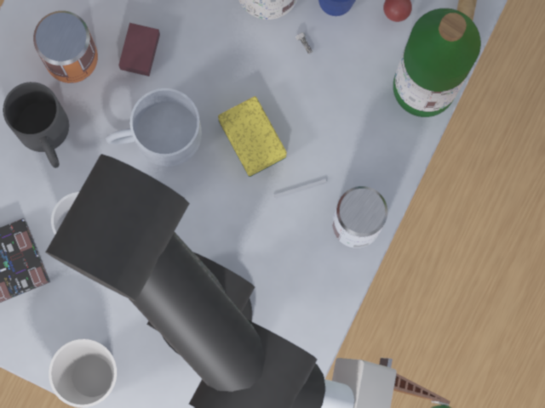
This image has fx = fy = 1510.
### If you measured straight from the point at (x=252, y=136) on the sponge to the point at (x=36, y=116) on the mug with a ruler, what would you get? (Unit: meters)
~0.3 m

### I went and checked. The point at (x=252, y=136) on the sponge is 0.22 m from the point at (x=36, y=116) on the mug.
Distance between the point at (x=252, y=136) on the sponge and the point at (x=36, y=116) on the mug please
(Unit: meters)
0.22 m

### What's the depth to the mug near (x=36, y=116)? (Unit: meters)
~1.52 m

